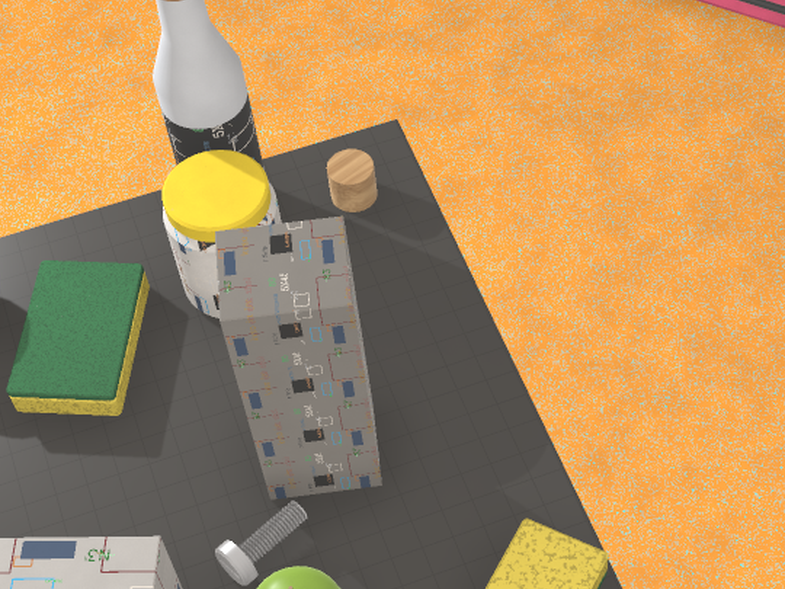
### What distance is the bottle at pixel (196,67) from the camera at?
102.9 cm.

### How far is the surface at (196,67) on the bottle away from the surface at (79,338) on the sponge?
20.3 cm.

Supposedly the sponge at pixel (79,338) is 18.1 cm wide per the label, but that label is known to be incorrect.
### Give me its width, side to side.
8 cm.

